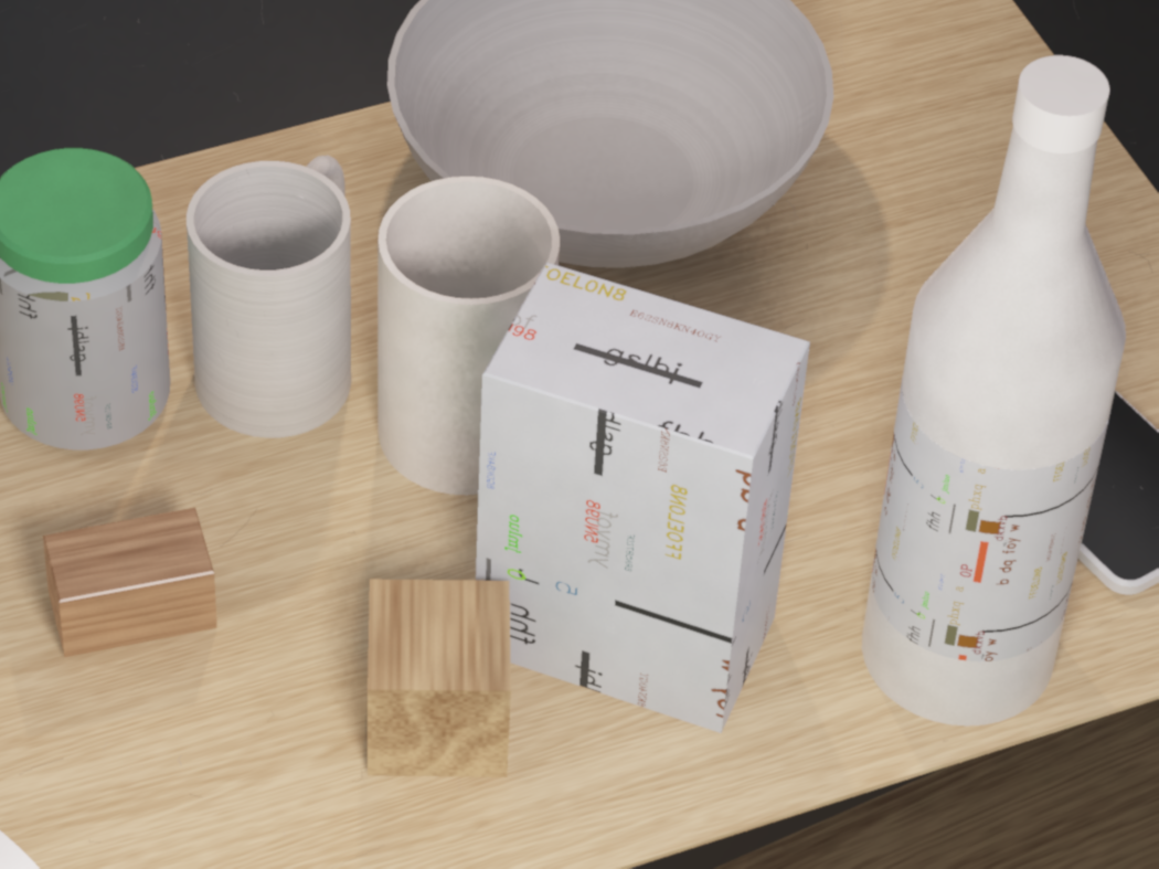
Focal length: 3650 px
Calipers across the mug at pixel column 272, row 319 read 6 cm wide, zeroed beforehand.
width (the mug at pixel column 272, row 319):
6 cm
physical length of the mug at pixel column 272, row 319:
11 cm
